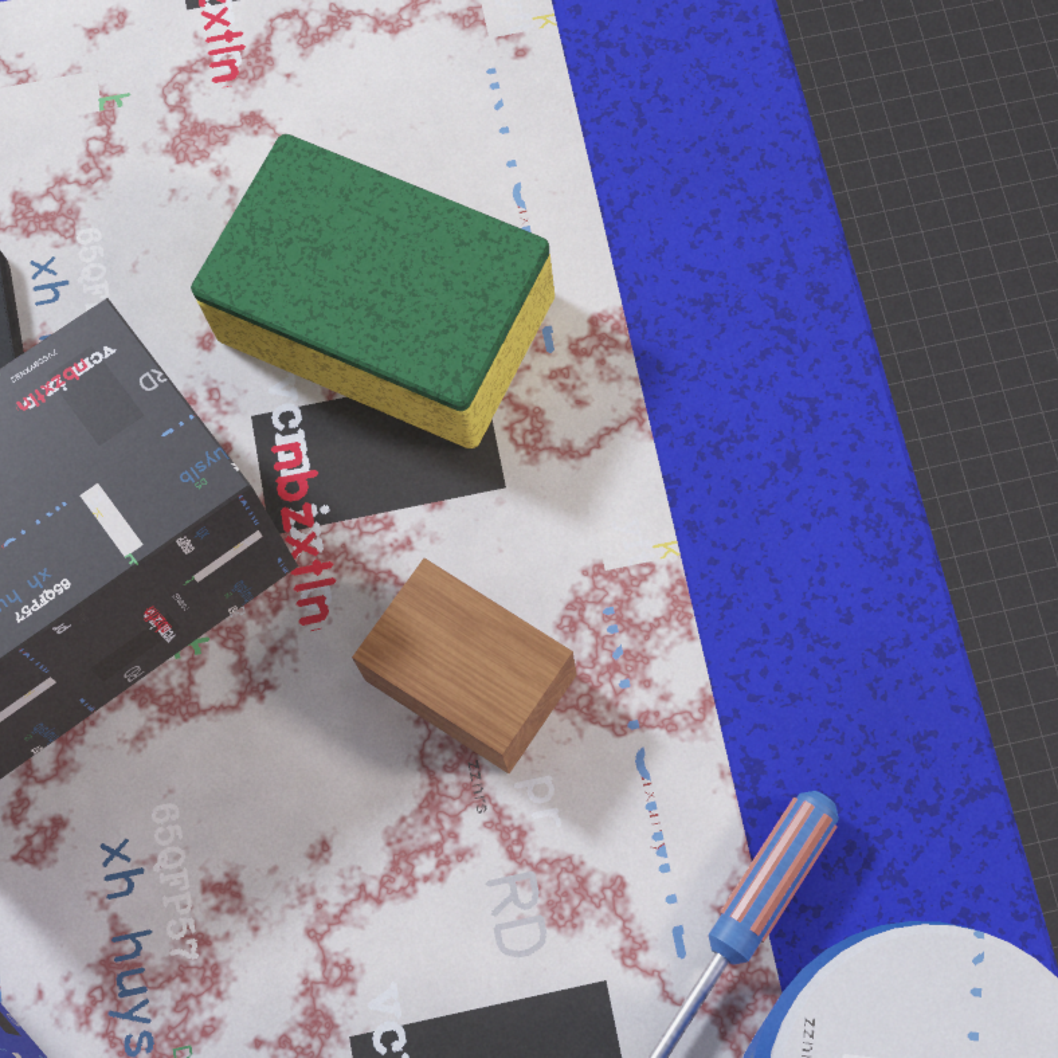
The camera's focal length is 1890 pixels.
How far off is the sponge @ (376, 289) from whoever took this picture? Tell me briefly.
That's 56.9 cm.

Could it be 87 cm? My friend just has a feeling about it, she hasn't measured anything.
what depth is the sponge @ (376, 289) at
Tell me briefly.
56.9 cm from the camera.

